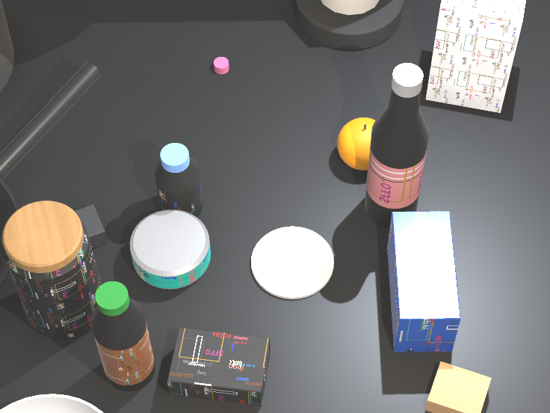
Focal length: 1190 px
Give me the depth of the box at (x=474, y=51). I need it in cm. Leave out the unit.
135.3
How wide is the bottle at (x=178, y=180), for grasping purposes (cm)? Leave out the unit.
4.6
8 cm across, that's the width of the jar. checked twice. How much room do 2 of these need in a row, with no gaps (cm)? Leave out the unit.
16
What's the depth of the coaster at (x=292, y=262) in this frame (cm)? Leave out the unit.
131.1
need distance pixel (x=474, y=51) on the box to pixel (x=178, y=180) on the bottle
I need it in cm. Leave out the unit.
37
